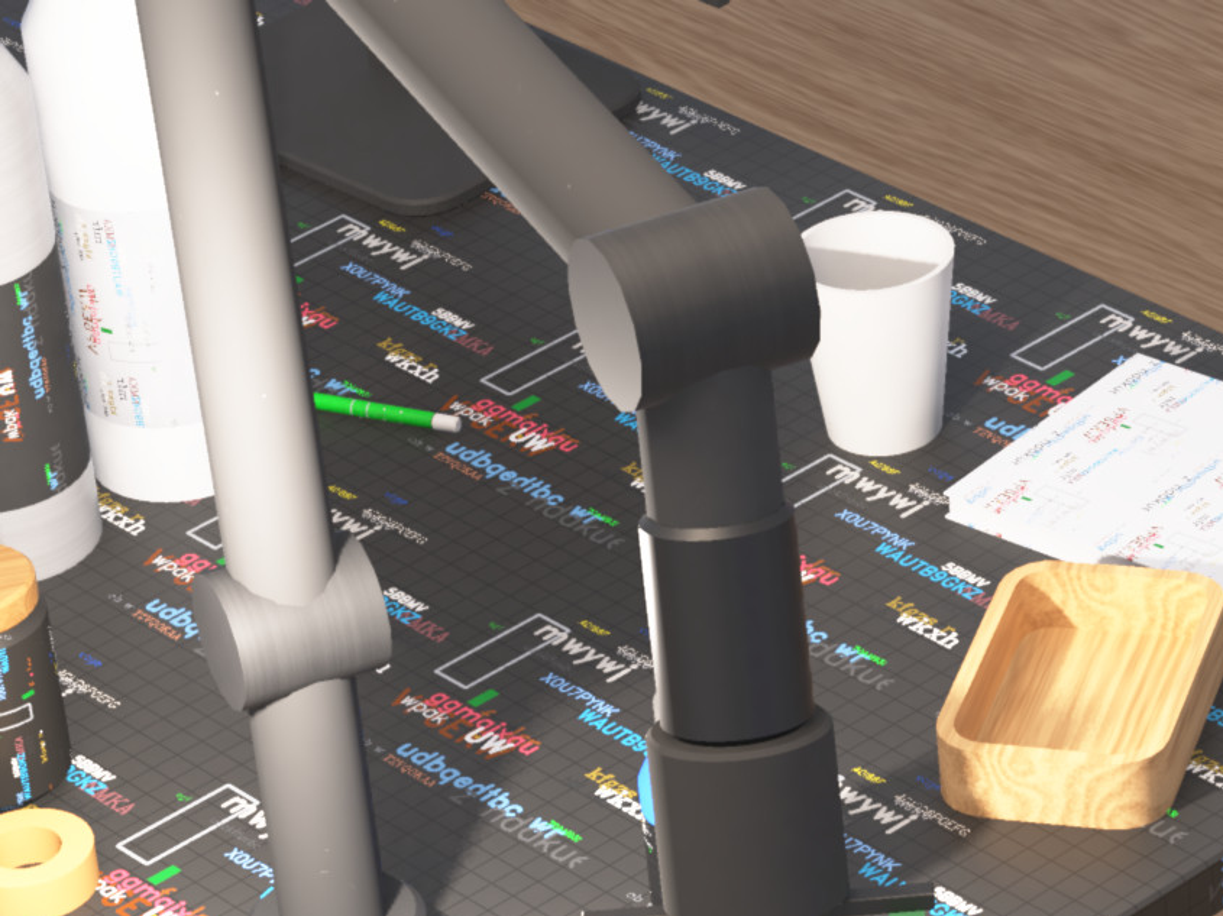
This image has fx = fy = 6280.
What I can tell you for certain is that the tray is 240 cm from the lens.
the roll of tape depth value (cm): 233
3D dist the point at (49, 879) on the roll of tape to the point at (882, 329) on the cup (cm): 43
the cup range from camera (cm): 252
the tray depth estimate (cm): 240
